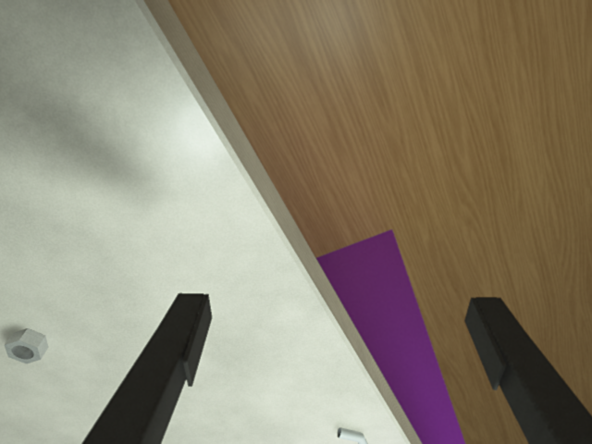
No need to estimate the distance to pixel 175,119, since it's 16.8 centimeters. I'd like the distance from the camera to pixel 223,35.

around 98.8 centimeters

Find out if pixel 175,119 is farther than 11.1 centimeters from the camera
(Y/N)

Y

